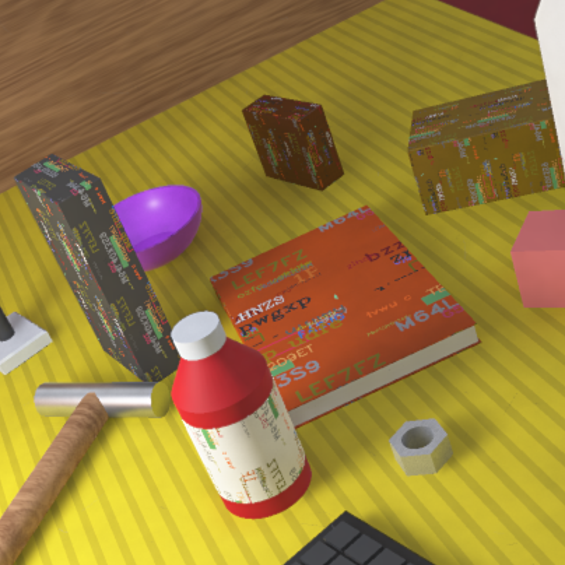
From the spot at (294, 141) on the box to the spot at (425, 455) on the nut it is 417mm.
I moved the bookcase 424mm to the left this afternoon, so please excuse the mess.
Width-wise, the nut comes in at 34mm.
